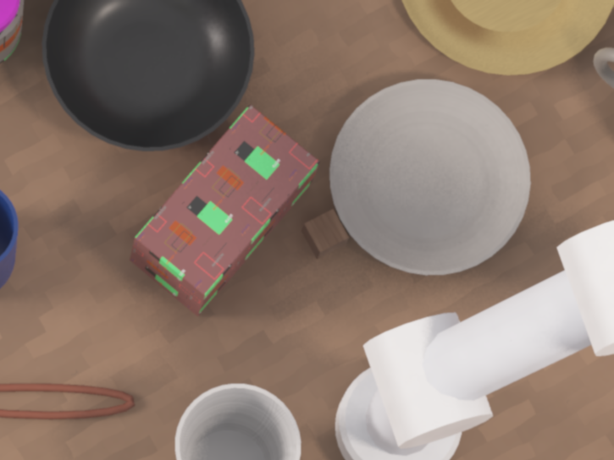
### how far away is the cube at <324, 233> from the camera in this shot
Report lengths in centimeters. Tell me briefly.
Its depth is about 288 cm.

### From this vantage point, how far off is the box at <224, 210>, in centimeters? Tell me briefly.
Around 283 cm.

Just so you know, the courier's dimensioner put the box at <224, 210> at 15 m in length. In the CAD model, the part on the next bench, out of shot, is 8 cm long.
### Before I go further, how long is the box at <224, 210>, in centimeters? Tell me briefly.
It looks closer to 15 cm, so I'd double-check that 15 m.

